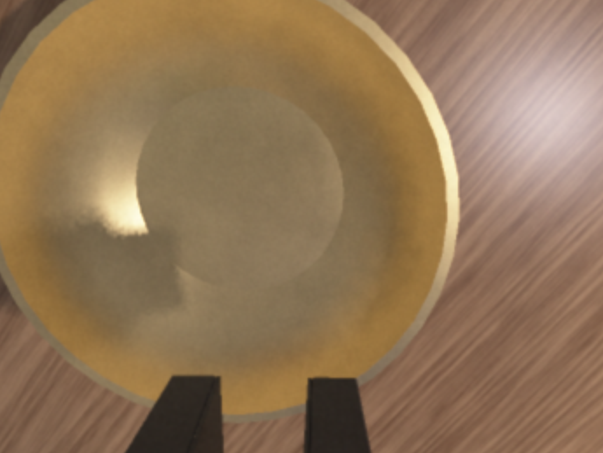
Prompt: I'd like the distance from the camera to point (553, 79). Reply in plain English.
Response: The distance between the lens and point (553, 79) is 16.2 centimeters.

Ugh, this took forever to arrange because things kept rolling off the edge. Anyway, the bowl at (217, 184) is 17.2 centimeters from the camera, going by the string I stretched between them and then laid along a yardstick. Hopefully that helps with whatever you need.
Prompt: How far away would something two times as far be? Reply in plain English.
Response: Going by the figure you gave, it's 34.4 centimeters.

